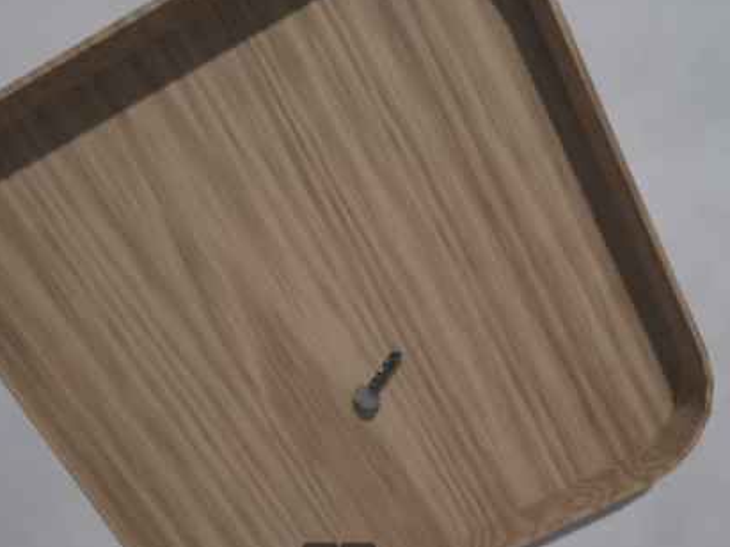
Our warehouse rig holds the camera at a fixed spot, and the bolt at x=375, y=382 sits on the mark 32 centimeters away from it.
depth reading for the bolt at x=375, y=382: 32 centimeters
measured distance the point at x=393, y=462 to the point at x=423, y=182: 15.3 centimeters
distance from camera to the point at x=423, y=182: 31.4 centimeters
